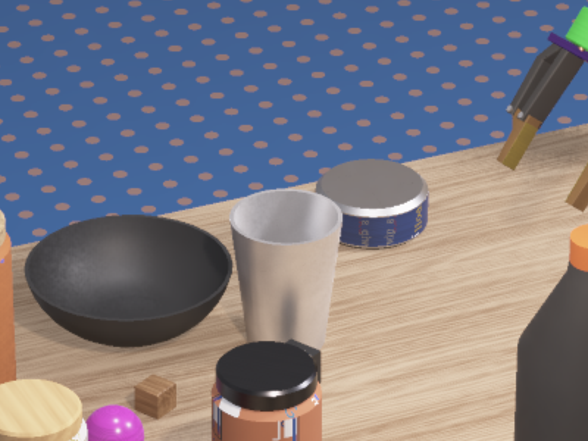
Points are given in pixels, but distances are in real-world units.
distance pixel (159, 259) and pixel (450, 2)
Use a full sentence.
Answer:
The 3D distance between pixel (159, 259) and pixel (450, 2) comes to 1.97 m.
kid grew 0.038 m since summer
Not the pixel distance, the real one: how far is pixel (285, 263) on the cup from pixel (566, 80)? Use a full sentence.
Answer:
Between pixel (285, 263) on the cup and pixel (566, 80), the distance is 0.24 m.
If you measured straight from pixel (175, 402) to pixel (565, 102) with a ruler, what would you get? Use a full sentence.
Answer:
A string stretched from pixel (175, 402) to pixel (565, 102) would measure 1.91 m.
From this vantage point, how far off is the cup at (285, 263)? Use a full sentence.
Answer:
Along the camera's viewing axis, the cup at (285, 263) is 2.76 m out.
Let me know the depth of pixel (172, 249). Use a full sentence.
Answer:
Measured from the camera, pixel (172, 249) is 2.89 m away.
